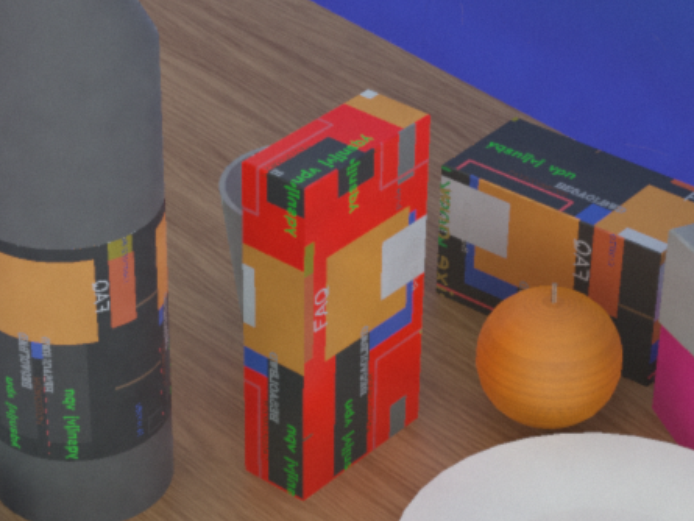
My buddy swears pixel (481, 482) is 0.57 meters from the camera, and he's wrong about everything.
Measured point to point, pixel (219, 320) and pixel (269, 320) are 0.17 meters apart.
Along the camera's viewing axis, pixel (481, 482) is 1.09 meters out.
